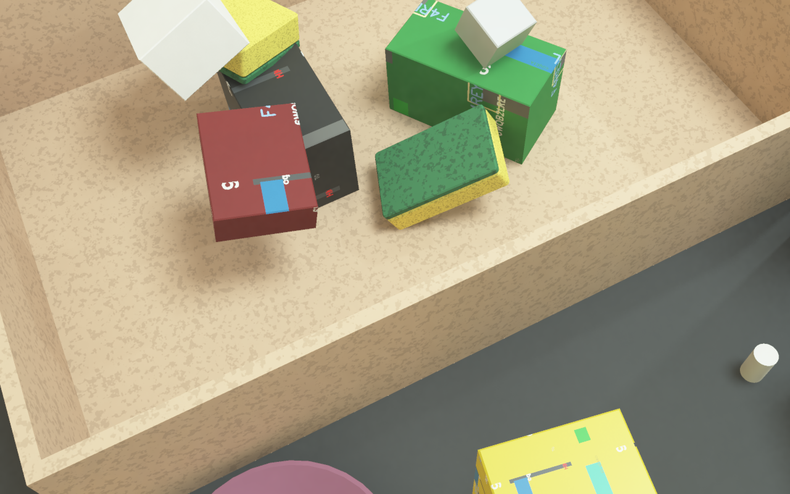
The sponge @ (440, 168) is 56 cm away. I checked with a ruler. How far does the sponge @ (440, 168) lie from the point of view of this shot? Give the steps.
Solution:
Depth = 56.0 cm, as given
So the depth is 56.0 cm.
